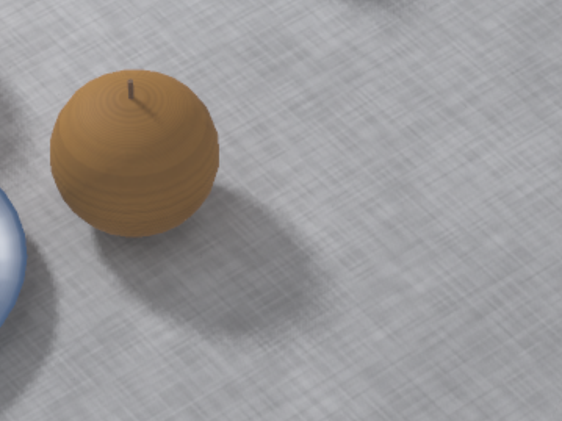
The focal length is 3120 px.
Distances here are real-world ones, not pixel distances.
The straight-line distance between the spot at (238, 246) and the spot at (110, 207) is 0.2 ft.
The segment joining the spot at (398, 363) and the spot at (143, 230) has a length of 0.4 ft.
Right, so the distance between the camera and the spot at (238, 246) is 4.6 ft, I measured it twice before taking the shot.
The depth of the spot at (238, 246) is 4.6 ft.
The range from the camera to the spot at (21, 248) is 4.5 ft.
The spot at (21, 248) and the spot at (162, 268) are 0.2 ft apart.
